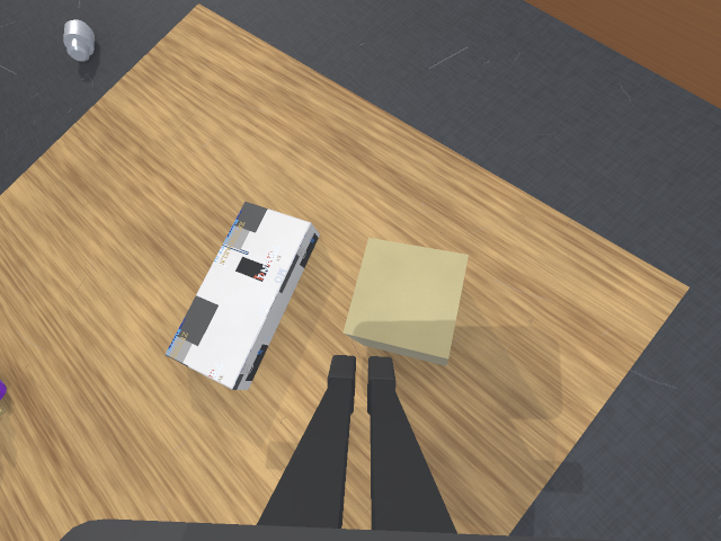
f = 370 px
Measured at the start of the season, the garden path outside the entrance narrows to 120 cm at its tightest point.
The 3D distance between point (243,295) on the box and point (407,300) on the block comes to 11 cm.
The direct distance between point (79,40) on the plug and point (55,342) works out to 29.1 cm.
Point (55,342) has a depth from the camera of 27.8 cm.
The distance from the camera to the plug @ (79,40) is 35.9 cm.
